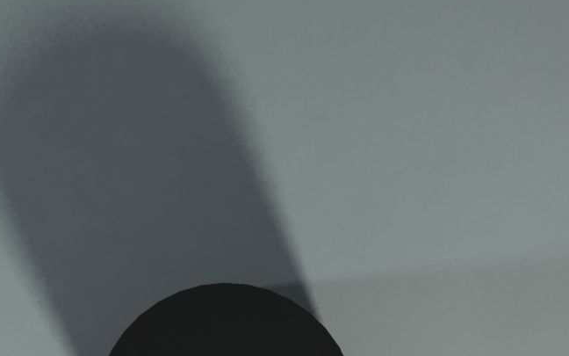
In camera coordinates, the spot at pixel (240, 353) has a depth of 205 mm.
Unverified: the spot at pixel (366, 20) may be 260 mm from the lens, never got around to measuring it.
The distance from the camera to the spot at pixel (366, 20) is 244 mm.
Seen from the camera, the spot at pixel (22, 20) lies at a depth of 242 mm.
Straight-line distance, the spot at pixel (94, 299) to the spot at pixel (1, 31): 59 mm.
